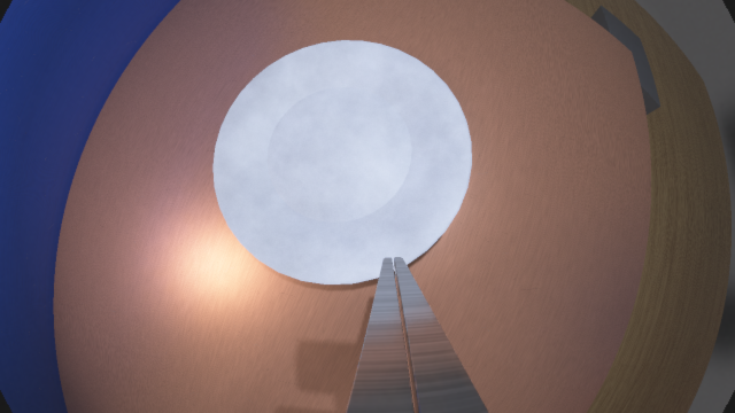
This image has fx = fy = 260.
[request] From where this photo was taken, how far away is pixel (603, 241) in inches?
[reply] It's about 8.1 in away.
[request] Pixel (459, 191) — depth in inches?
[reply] Approximately 7.8 in.
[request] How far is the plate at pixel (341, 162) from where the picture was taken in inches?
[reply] Maybe 8.9 in.
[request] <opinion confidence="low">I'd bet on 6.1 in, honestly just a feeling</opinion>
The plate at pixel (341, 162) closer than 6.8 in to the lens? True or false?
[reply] false
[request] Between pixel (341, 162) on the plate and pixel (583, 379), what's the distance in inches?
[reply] Close to 15.1 in.
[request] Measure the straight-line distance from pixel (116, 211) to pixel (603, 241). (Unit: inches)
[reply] I get 24.7 in.
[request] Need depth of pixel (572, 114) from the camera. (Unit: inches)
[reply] Looks like 9.1 in.
